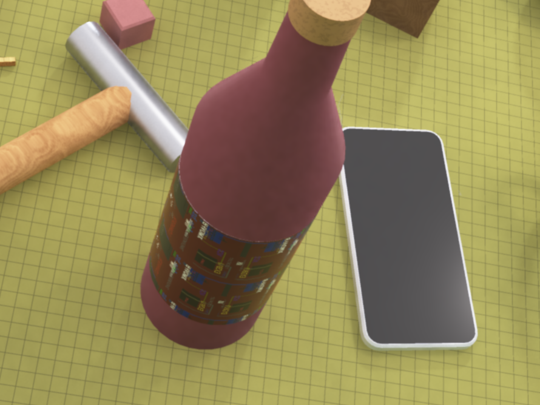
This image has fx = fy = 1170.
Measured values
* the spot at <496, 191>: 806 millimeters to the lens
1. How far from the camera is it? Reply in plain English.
It's 806 millimeters.
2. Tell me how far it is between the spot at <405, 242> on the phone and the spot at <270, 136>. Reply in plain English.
263 millimeters
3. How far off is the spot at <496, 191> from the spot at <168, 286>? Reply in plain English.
Straight line: 269 millimeters.
